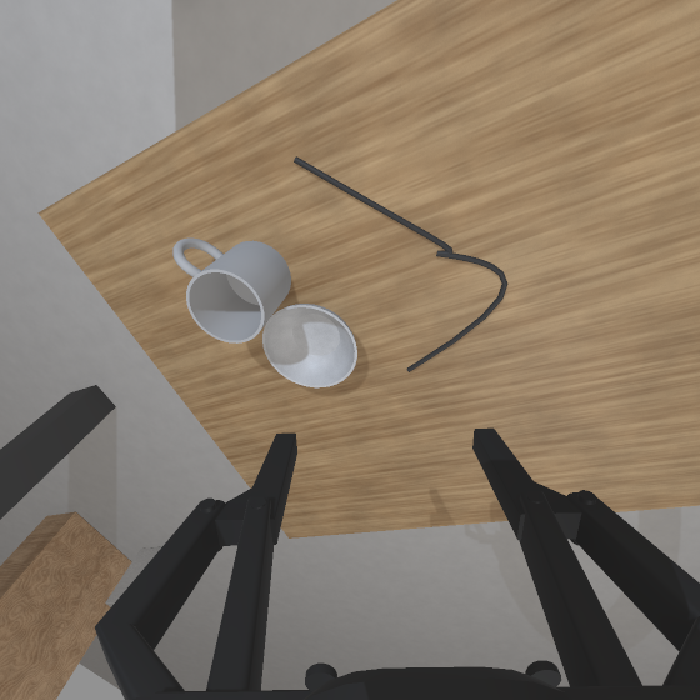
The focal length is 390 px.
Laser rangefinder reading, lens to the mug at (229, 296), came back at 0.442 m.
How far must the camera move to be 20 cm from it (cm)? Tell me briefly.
Going by the figure you gave, it's 24.2 cm.
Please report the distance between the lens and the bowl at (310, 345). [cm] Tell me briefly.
47.5 cm from the camera.
